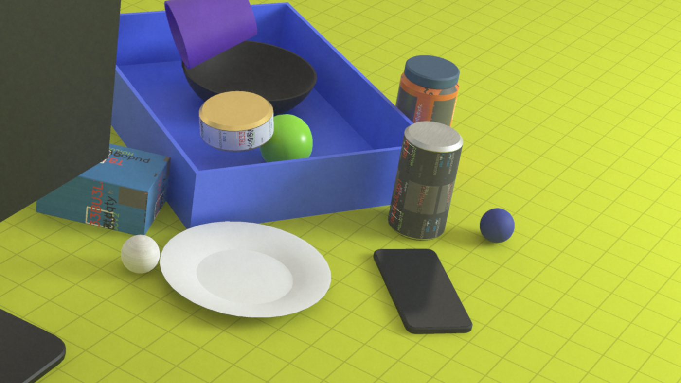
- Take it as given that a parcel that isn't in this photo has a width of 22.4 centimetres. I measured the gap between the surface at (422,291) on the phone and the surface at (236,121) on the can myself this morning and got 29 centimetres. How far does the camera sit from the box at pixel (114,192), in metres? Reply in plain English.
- The camera is 1.58 metres from the box at pixel (114,192).
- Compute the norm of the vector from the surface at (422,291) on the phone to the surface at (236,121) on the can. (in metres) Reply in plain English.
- No need to estimate: it's 0.29 metres.
